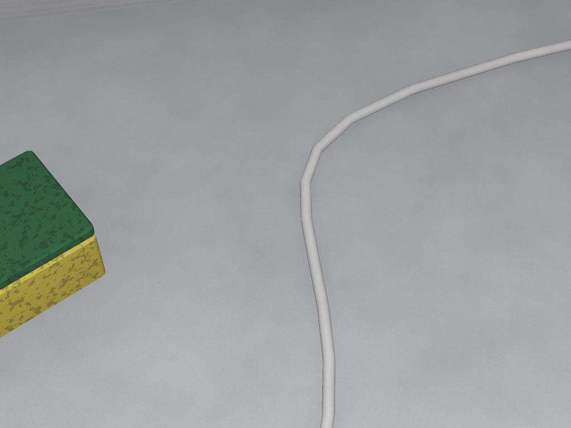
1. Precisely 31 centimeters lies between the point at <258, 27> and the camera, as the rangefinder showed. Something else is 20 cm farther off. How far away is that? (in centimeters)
51 cm
